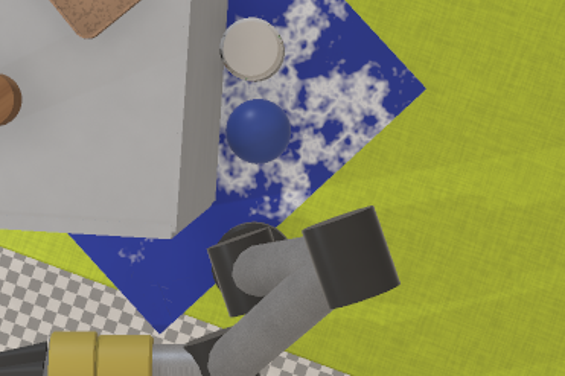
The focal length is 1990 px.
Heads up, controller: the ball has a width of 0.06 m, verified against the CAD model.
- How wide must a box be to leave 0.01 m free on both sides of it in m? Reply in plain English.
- That comes to 0.08 m.
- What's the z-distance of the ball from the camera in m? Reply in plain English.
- The distance from the camera to the ball is 1.86 m.
